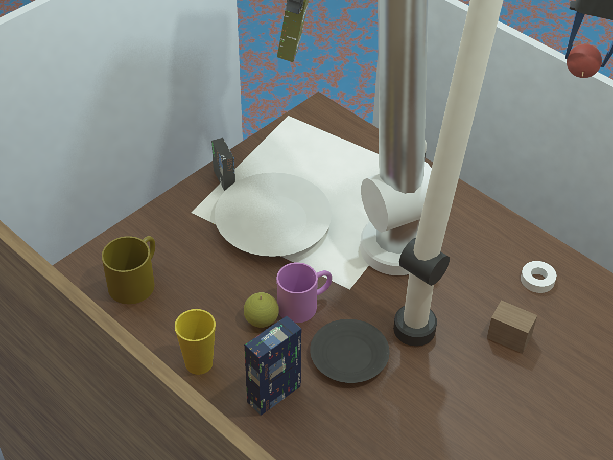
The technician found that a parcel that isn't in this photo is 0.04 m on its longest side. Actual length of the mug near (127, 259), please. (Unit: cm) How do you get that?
Depth ≈ 196.5 cm
Endpoints: (128, 236), (128, 303)
Apparent size = 303 - 236 = 67 px
Focal length ≈ 1040 px
True size = depth * apparent size / focal length = 196.5 * 67 / 1040 = 12.7 cm
